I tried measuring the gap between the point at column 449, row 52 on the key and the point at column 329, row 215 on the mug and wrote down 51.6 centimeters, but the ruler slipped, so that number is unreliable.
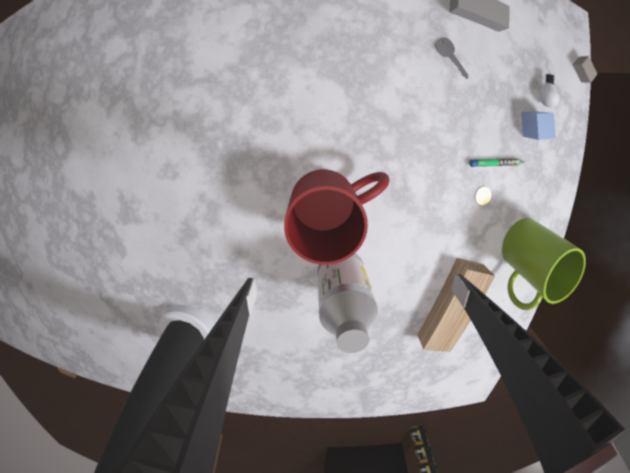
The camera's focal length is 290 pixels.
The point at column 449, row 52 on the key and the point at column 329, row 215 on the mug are 24 centimeters apart.
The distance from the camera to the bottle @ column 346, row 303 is 26.7 centimeters.
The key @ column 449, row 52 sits 25.7 centimeters from the camera.
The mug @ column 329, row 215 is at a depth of 33.5 centimeters.
